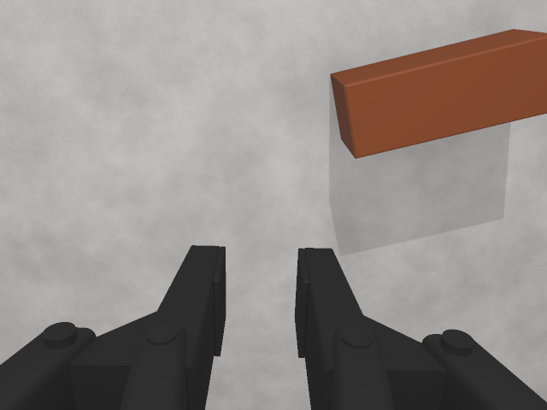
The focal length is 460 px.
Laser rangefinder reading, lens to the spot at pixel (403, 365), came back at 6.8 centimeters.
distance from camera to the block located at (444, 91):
28.6 centimeters
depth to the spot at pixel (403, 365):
6.8 centimeters
